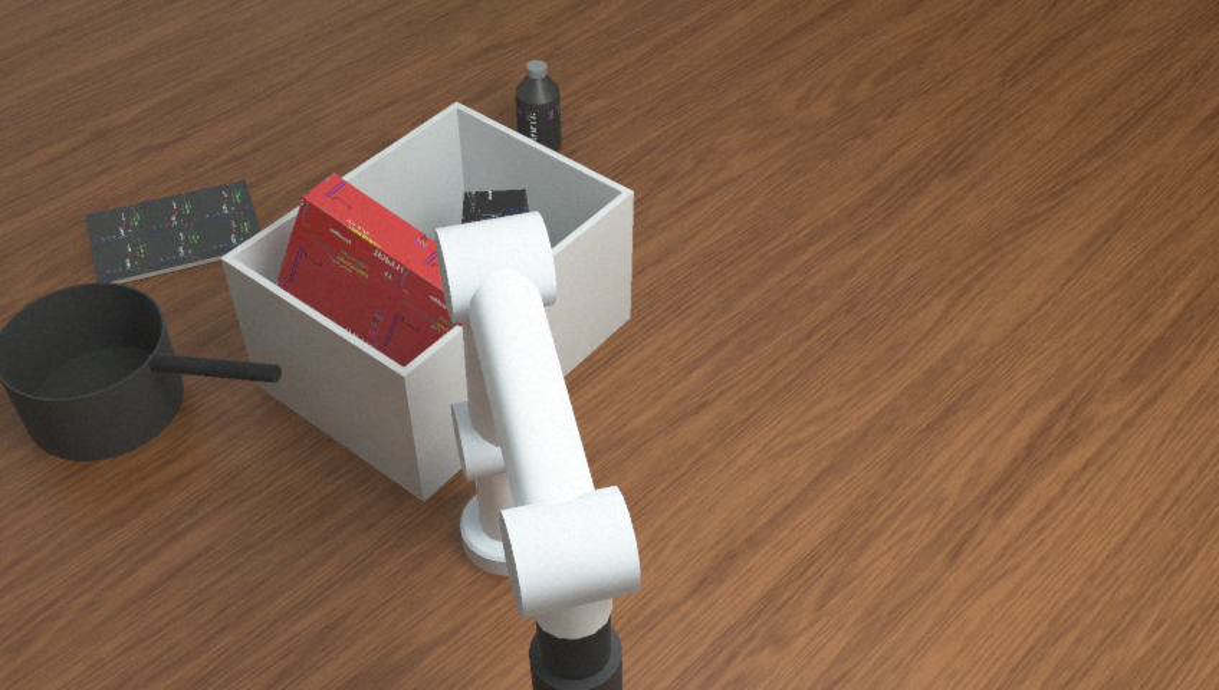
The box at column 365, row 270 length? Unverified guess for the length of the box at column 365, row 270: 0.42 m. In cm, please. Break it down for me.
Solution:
Depth ≈ 144.0 cm
Endpoints: (294, 222), (452, 327)
Apparent size = √((452 − 294)² + (327 − 222)²) = 190 px
Focal length ≈ 1290 px
Actual size = depth × apparent size ÷ focal length = 144.0 × 190 ÷ 1290 = 21.2 cm
